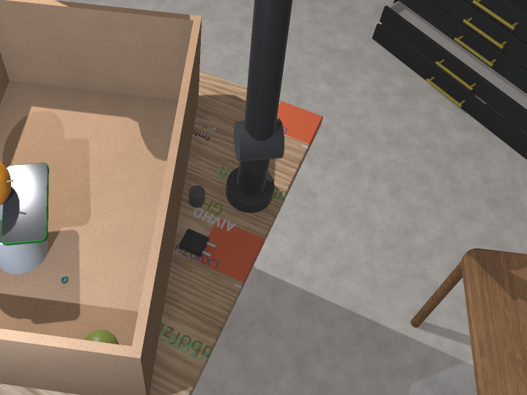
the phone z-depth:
993 millimeters.
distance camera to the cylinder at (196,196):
1113 millimeters.
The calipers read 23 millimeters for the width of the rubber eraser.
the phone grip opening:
70 millimeters.
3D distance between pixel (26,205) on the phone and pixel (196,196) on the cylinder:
292 millimeters.
